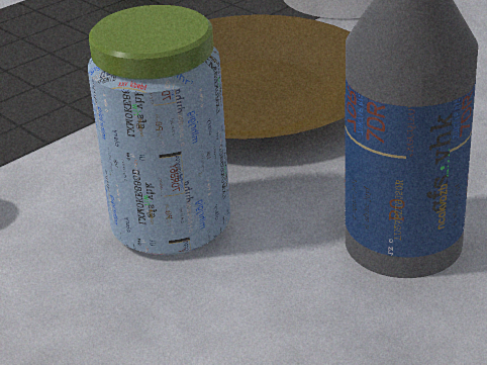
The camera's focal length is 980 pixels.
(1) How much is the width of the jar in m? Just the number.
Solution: 0.07
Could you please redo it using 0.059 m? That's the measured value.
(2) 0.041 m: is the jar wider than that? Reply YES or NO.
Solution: YES
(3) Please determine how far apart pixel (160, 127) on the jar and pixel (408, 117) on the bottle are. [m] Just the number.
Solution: 0.112
